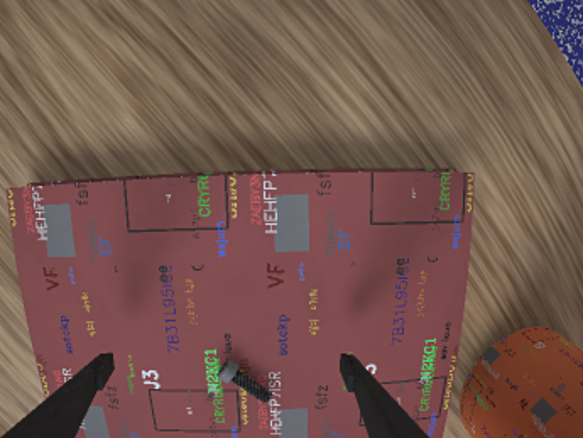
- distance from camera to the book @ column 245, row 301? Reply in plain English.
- Along the camera's viewing axis, the book @ column 245, row 301 is 17.6 cm out.
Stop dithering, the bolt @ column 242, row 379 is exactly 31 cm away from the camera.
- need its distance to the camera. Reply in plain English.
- The bolt @ column 242, row 379 has a depth from the camera of 31 cm.
